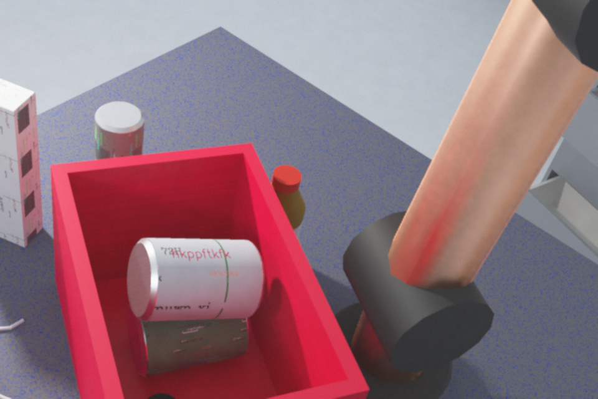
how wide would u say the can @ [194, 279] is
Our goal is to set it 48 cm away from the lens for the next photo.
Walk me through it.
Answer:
Distance: about 73.5 cm
Edge pixels: (195, 239), (195, 319)
Size in pixels = 319 - 239 = 80 px
Focal length: about 810 px
Actual size = distance * size in pixels / focal length = 73.5 * 80 / 810 = 7.3 cm
